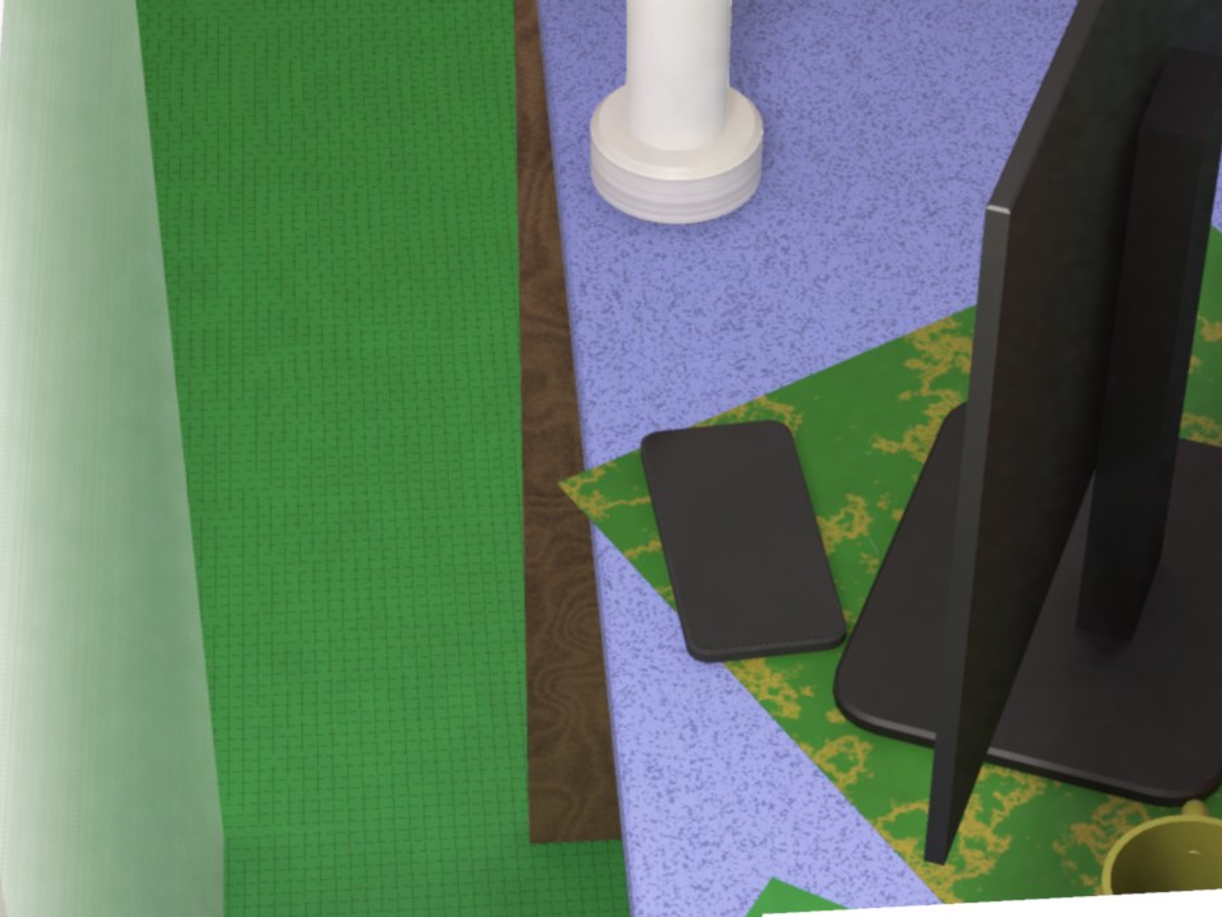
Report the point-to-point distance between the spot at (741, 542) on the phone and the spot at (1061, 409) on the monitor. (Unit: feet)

0.9 feet

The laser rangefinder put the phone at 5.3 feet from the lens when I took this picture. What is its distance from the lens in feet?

5.3 feet

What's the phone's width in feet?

0.2 feet

